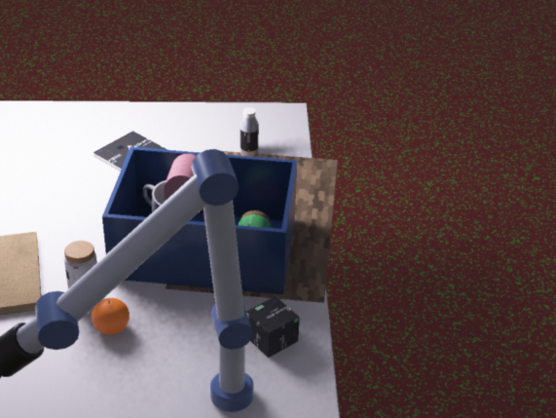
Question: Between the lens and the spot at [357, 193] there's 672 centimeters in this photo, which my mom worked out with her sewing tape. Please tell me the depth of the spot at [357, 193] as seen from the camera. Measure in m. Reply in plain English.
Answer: 6.72 m, as you mentioned.

